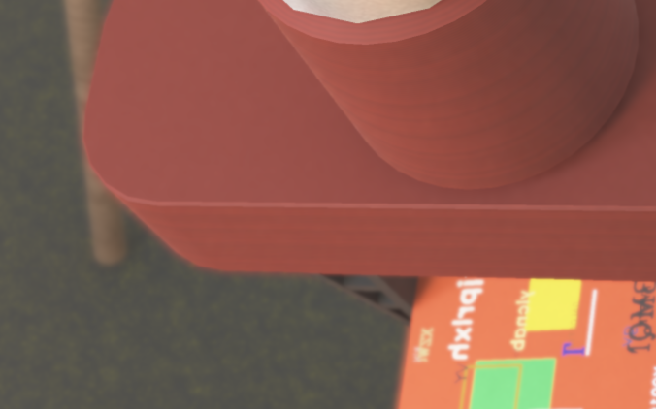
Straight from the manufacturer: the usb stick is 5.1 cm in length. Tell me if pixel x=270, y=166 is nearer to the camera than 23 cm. No.
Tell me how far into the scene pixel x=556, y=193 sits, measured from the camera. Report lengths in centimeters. 32.2 cm.
